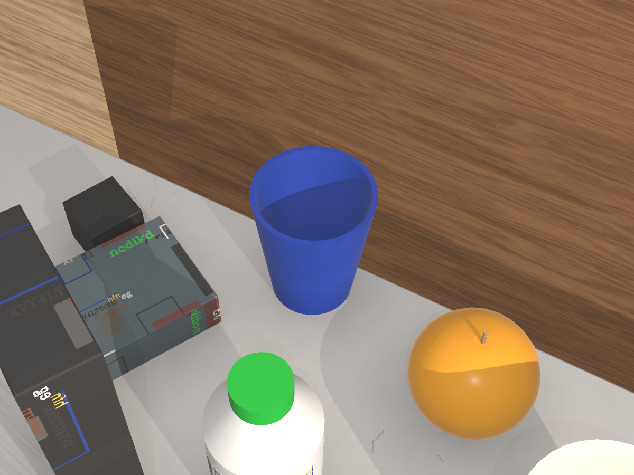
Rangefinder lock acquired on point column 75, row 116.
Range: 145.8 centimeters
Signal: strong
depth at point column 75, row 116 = 145.8 centimeters
